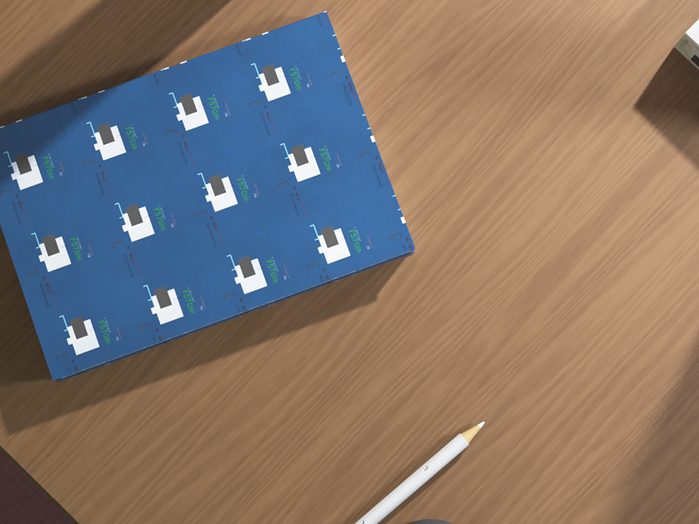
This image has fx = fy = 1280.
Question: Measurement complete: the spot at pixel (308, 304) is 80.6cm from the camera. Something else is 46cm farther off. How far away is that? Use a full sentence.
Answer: Going by the figure you gave, it's 126.6cm.

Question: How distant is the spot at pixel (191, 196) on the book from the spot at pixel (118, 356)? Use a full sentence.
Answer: The segment joining the spot at pixel (191, 196) on the book and the spot at pixel (118, 356) has a length of 10.8cm.

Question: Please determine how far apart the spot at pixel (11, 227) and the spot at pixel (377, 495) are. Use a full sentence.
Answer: Measured in 3D, the distance from the spot at pixel (11, 227) to the spot at pixel (377, 495) is 28cm.

